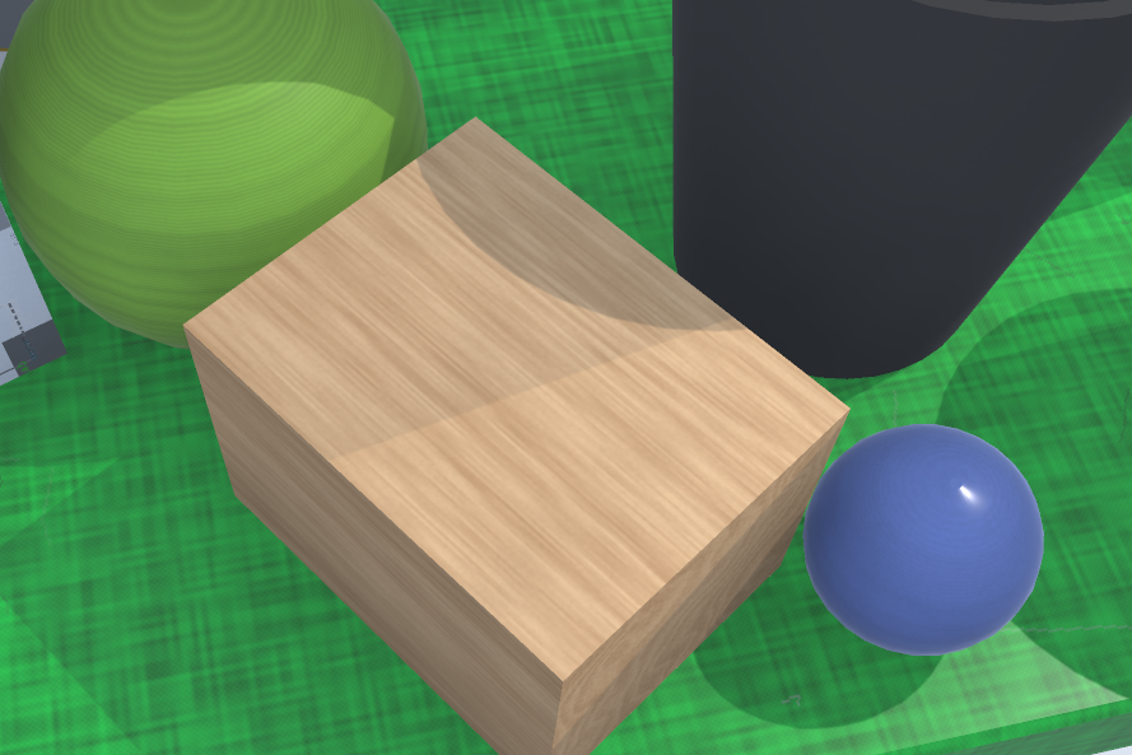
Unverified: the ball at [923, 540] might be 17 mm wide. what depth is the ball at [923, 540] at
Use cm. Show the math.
True size ≈ 3.8 cm
Endpoints: (804, 539), (1043, 539)
Size in the image = 1043 - 804 = 239 px
Focal length ≈ 1390 px
Distance = focal length · true size / size in the image = 1390 · 3.8 / 239 = 22.1 cm
